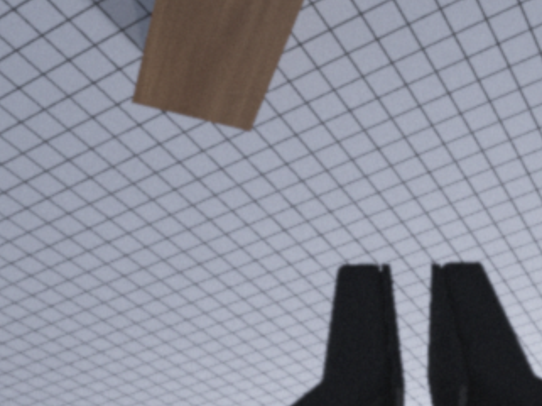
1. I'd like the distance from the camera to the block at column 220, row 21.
The camera is 27.9 cm from the block at column 220, row 21.
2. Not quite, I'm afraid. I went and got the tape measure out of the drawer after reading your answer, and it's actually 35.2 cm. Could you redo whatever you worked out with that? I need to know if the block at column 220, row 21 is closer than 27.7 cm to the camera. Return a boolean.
False
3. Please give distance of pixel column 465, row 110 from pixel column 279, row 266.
It comes to 23.4 cm.
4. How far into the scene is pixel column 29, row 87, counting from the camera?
45.3 cm.
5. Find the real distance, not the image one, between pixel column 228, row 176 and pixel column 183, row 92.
13.4 cm
